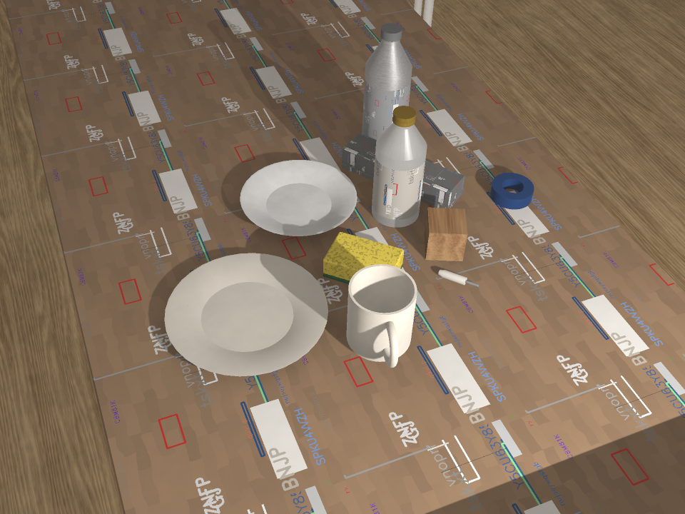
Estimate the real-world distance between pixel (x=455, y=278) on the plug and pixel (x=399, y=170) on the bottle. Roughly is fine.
Around 16 cm

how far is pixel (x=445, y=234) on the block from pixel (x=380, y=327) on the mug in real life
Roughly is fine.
Around 20 cm

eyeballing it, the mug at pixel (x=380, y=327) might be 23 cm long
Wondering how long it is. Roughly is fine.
Around 12 cm

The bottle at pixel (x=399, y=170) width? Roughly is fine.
Around 7 cm

